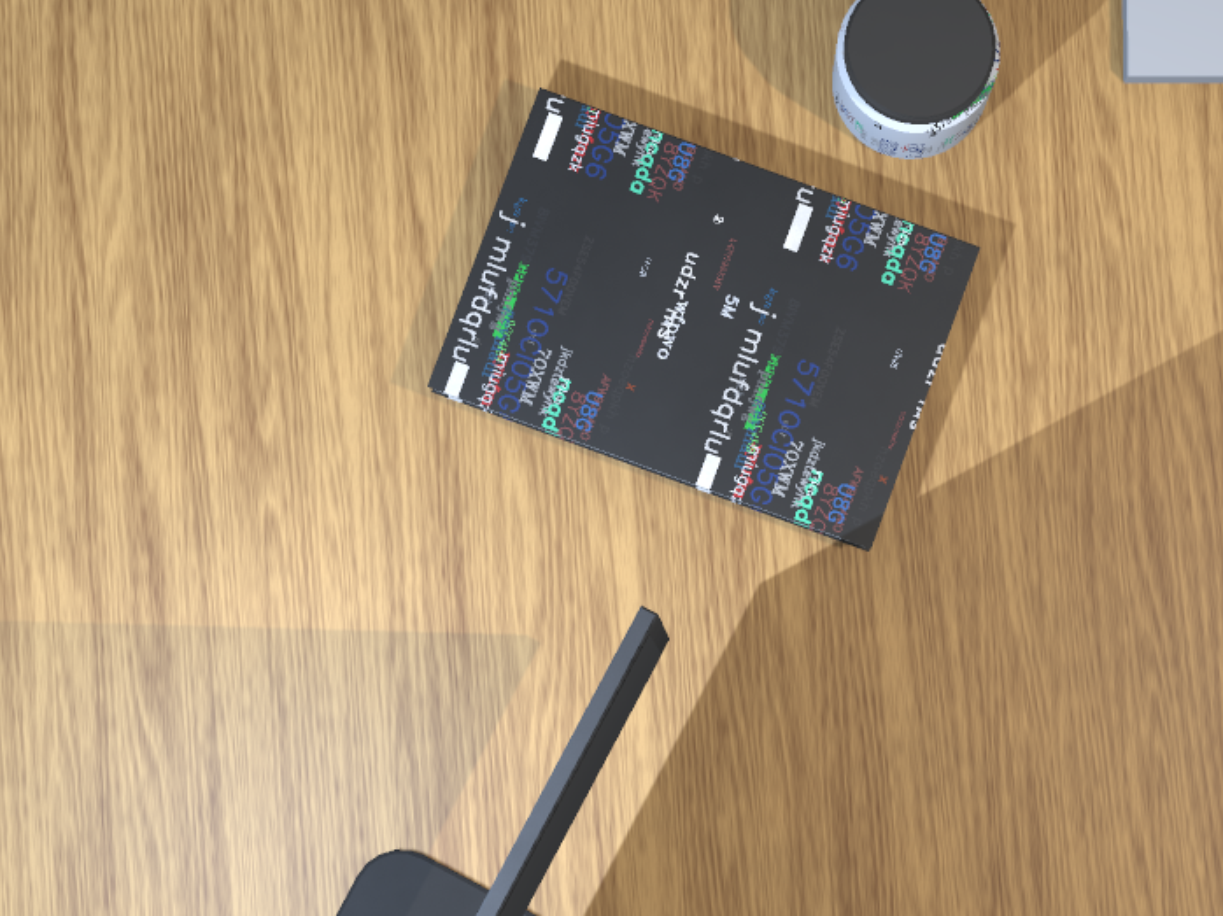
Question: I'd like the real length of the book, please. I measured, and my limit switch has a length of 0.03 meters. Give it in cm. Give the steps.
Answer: Distance ≈ 202.8 cm
Opposite edges: (482, 238), (924, 399)
Apparent span = √((924 - 482)² + (399 - 238)²) = 470 px
Focal length ≈ 3870 px
Physical span = distance · apparent span / focal length = 202.8 · 470 / 3870 = 24.6 cm
